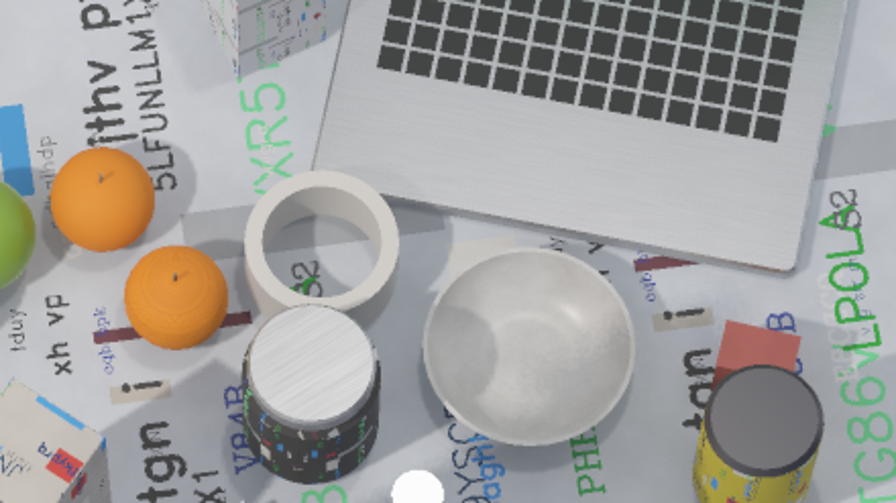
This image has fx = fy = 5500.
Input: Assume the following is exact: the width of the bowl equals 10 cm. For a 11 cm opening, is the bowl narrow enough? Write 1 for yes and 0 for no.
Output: 1
